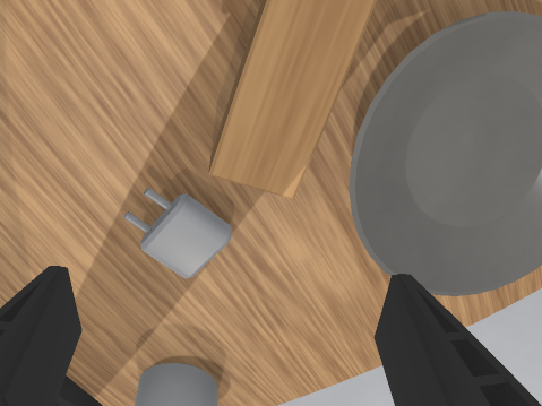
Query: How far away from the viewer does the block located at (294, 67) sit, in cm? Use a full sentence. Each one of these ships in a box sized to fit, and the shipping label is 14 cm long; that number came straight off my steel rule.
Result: In camera coordinates, the block located at (294, 67) has a depth of 18 cm.
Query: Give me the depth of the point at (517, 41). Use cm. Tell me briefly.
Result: The camera depth at the point at (517, 41) is 19 cm.
